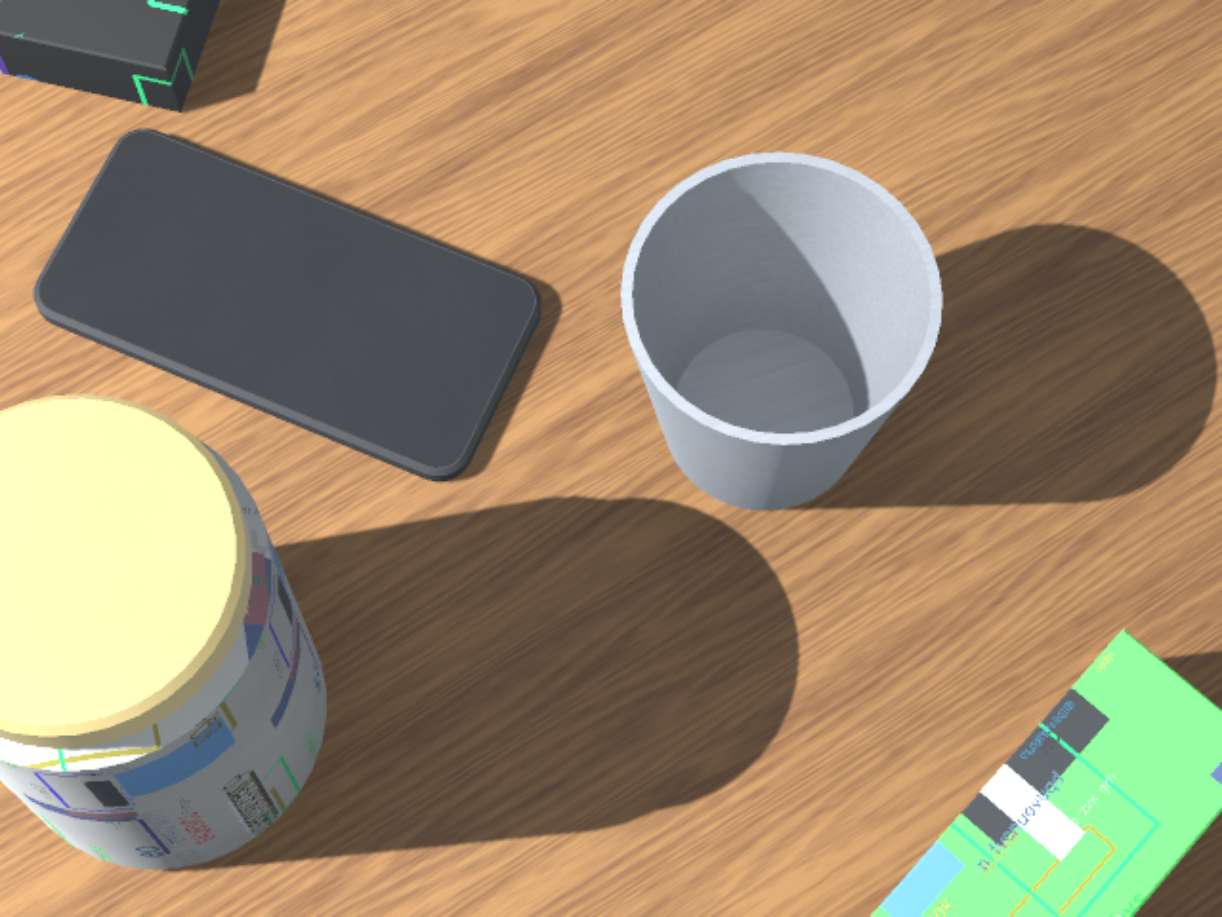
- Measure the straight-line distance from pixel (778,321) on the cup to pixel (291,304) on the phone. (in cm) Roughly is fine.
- 15 cm
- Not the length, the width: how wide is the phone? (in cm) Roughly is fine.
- 7 cm
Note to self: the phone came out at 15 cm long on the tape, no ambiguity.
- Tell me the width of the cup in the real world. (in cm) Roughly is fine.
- 9 cm
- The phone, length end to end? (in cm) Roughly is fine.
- 15 cm
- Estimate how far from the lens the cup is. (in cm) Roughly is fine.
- 75 cm
